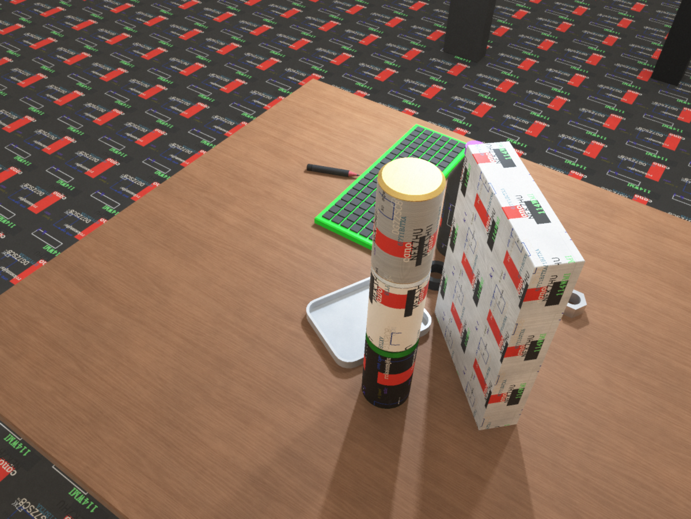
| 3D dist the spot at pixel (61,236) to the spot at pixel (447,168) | 1.48 metres |
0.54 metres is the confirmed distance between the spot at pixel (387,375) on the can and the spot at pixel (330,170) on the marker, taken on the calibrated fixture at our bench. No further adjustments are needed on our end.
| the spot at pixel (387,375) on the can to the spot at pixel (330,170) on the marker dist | 0.54 metres |
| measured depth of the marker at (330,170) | 1.25 metres |
